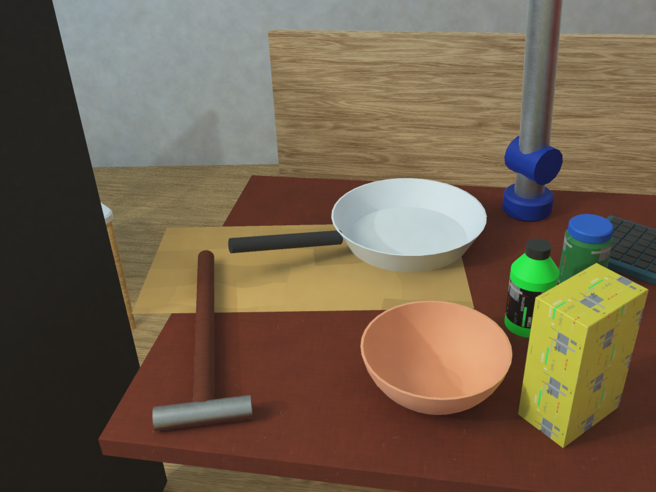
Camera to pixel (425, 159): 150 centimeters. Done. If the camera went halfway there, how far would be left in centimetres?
That would be 75 centimeters.
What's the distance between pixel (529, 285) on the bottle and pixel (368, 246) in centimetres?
It comes to 29.8 centimeters.
